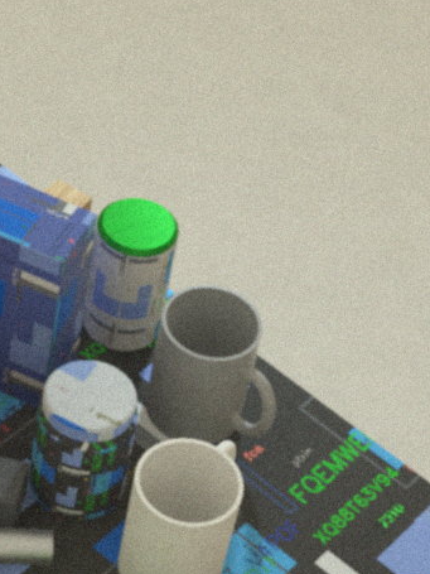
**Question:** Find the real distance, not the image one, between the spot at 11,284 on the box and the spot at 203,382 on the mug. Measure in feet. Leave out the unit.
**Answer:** 0.5

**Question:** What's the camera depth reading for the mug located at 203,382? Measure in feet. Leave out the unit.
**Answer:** 4.4

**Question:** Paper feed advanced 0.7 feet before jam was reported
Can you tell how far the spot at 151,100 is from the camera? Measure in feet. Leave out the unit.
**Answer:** 9.2

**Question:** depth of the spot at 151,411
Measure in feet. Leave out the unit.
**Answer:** 4.6

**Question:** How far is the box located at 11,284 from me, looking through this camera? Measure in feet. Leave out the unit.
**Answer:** 4.3

